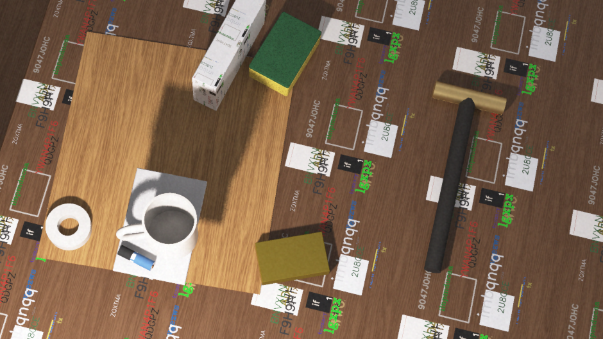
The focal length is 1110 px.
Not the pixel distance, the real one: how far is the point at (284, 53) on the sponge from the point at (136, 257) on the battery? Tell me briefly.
Close to 0.42 meters.
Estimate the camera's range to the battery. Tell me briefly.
It's roughly 1.47 meters from the lens.
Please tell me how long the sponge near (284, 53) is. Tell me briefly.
It's about 0.11 meters long.
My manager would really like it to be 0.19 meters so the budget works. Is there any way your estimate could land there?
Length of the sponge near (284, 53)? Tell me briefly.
About 0.11 meters, I think.
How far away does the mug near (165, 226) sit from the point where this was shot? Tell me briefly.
1.49 meters.
